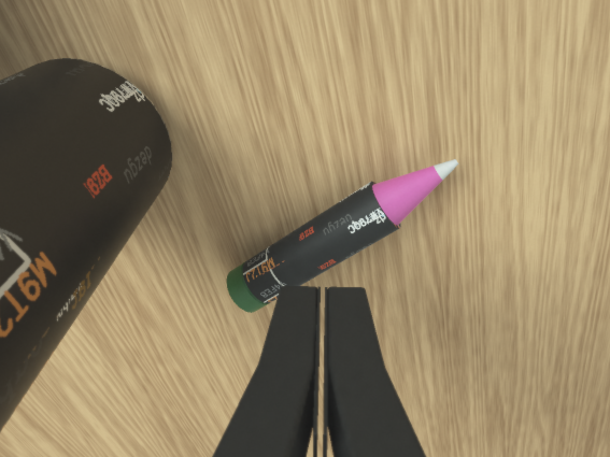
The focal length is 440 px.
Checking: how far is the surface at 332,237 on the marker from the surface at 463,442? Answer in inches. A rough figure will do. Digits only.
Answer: 7
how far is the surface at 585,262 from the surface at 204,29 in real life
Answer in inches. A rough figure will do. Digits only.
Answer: 6
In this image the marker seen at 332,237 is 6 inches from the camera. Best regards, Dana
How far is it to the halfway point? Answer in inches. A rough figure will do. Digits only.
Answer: 3
